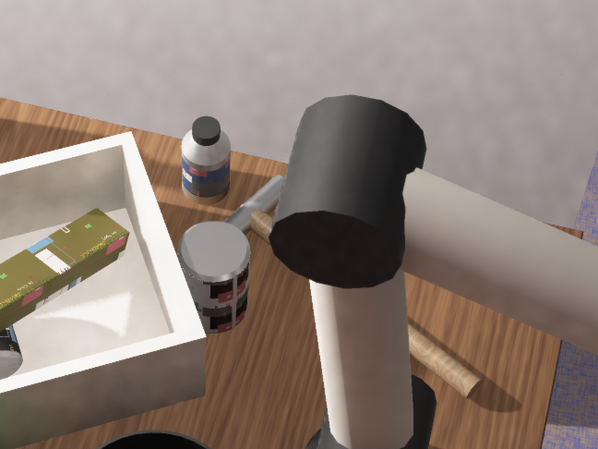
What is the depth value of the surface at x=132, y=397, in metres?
1.79 meters
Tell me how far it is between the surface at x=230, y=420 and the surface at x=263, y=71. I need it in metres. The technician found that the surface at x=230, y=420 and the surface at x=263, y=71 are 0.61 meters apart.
0.61 meters
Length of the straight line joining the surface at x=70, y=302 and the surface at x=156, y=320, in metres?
0.09 meters
